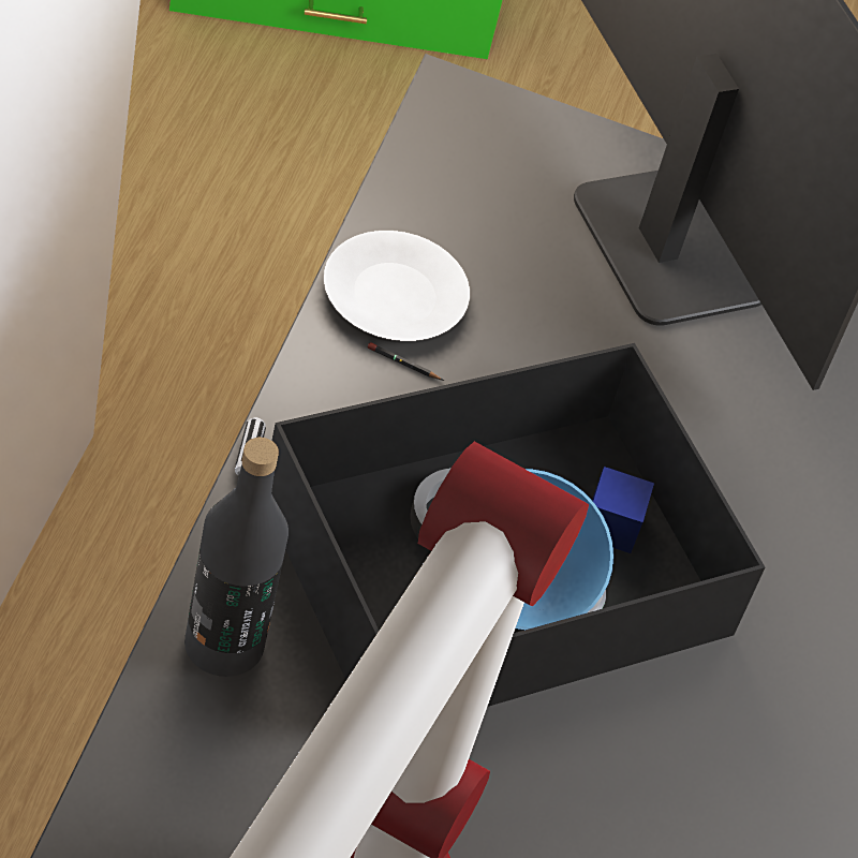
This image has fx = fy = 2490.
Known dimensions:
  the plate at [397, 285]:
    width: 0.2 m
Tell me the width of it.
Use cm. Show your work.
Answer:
Actual size ≈ 20.0 cm (given)
There's nothing to calculate: the width is 20.0 cm.
